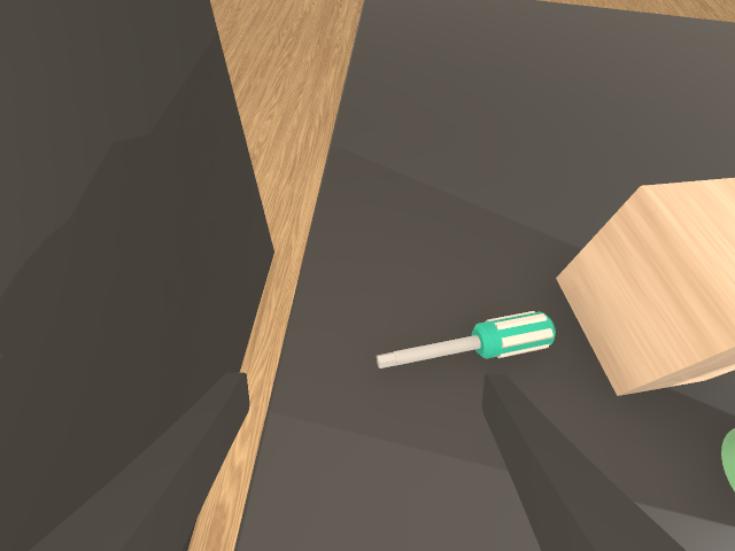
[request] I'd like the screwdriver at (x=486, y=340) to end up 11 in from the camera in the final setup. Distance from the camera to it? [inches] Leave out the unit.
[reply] 8.4
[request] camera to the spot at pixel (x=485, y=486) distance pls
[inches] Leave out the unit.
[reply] 7.5
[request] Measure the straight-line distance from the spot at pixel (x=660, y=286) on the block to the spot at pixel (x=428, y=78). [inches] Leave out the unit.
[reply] 12.3
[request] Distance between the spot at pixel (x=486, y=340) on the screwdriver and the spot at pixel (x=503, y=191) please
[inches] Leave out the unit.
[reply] 6
